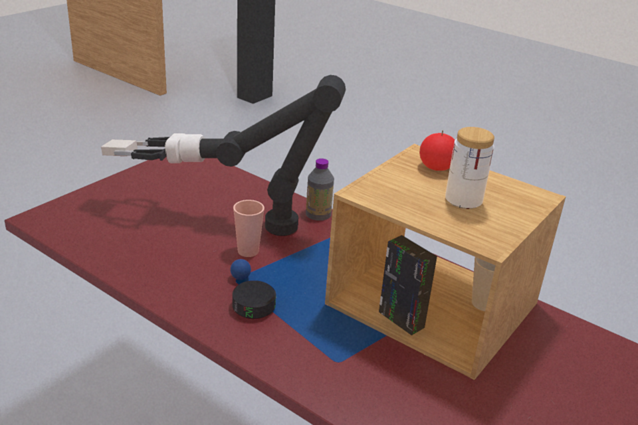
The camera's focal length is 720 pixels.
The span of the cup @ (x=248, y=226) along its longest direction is 12 centimeters.
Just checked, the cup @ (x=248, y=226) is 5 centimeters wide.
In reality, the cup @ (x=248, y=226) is 5 centimeters wide.
